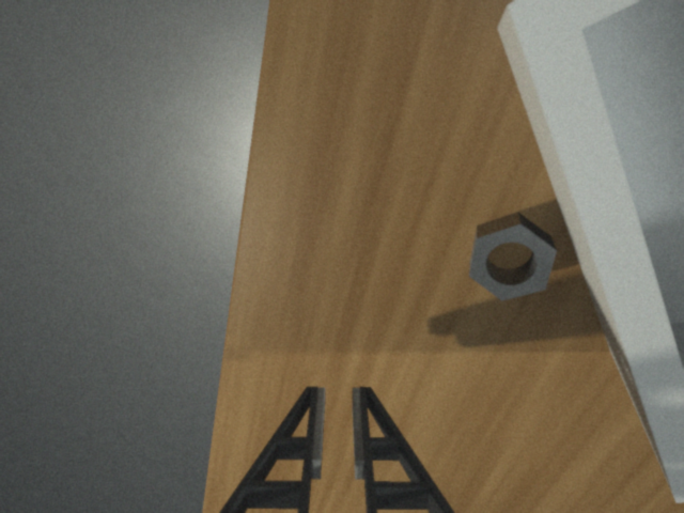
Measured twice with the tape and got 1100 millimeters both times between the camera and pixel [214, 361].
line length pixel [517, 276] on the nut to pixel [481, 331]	24 millimeters.
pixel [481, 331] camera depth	130 millimeters.
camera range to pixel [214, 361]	1100 millimeters.
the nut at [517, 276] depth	114 millimeters.
